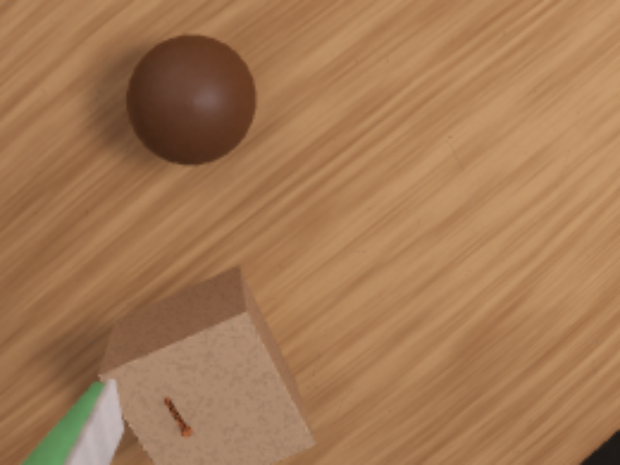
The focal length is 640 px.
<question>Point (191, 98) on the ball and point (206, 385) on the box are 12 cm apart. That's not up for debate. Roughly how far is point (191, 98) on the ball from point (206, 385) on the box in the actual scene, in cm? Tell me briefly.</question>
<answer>Point (191, 98) on the ball and point (206, 385) on the box are 12 cm apart.</answer>
